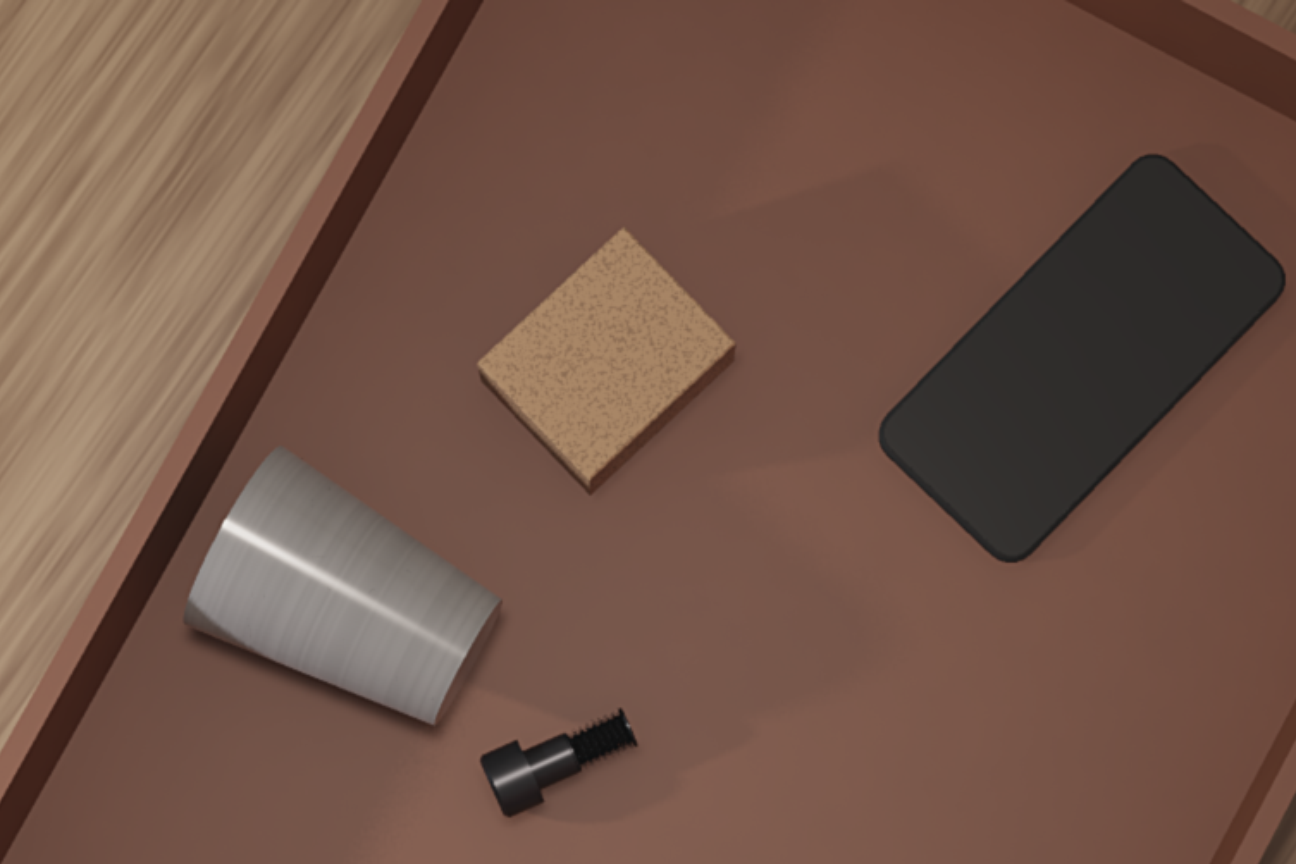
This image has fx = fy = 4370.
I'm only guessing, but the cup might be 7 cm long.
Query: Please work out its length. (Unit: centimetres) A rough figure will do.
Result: 10
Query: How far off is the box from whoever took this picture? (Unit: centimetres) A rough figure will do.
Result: 156
